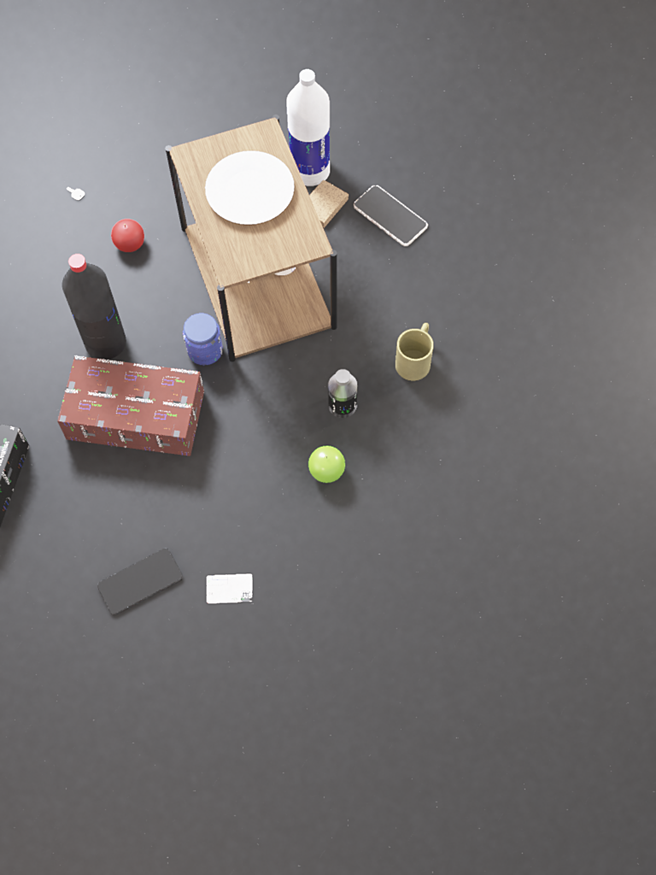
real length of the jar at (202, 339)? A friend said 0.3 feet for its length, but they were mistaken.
0.4 feet
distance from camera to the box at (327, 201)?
8.9 feet
